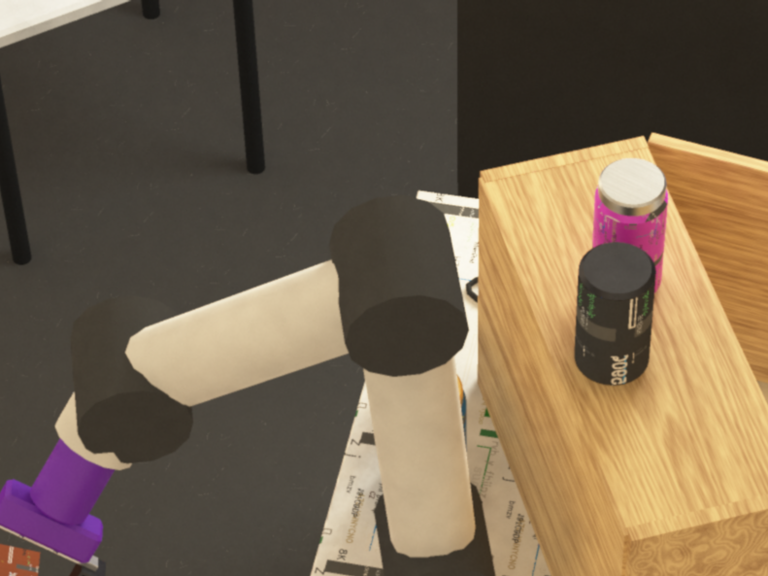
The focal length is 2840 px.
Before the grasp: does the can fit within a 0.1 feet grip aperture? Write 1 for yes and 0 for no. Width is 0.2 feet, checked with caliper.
0
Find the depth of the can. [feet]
about 7.5 feet
